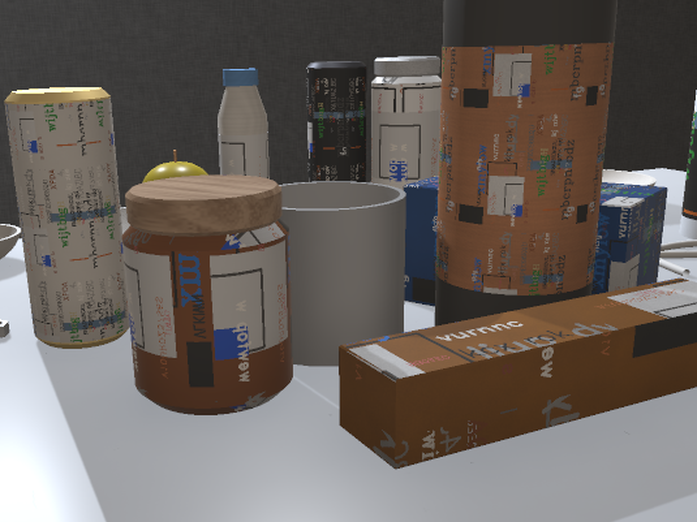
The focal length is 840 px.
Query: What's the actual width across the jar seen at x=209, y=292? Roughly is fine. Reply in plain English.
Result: The jar seen at x=209, y=292 measures 3 in across.
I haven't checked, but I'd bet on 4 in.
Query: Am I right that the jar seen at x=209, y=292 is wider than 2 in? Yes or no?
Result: Yes.
